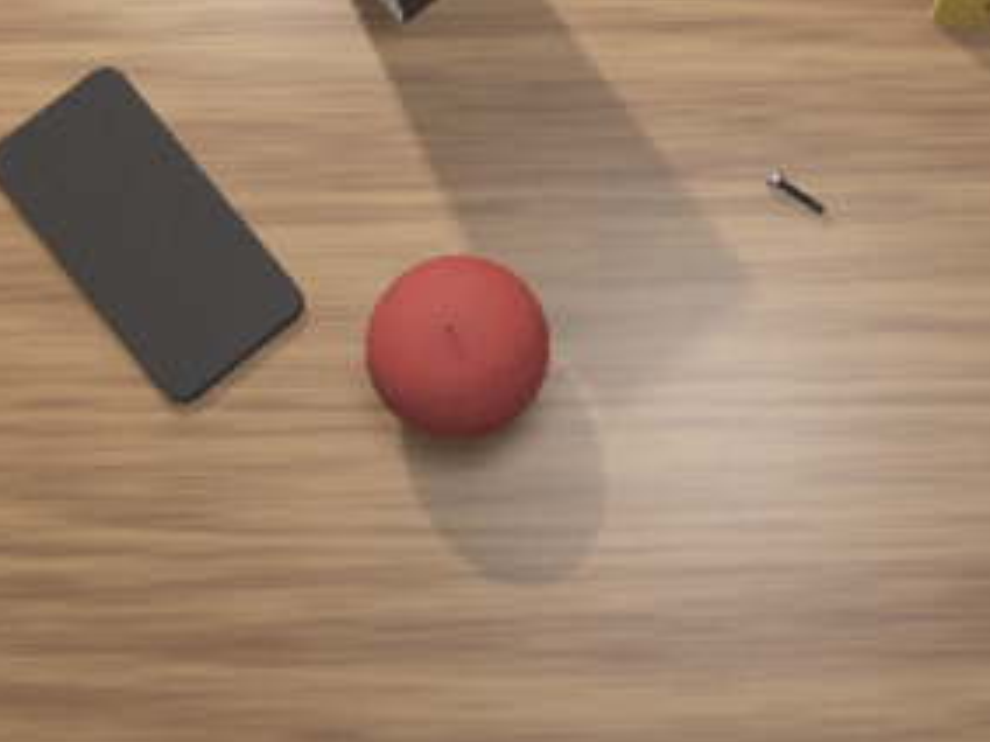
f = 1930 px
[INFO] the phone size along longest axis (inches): 6
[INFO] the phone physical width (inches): 3
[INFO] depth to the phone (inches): 36
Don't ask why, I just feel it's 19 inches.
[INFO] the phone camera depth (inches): 36
